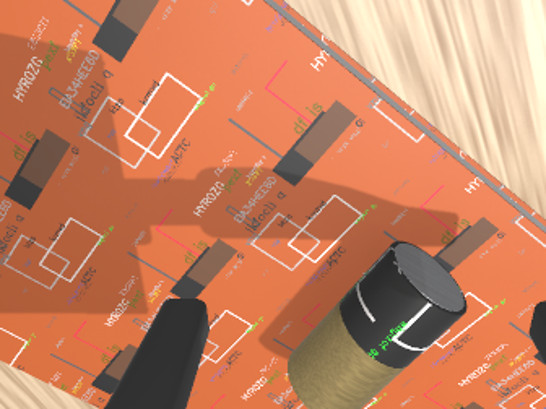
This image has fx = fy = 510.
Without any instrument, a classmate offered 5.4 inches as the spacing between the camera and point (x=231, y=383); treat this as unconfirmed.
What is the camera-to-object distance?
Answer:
Roughly 7 inches.
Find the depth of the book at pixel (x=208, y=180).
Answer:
Roughly 5.5 inches.
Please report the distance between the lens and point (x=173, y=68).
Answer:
Roughly 5 inches.
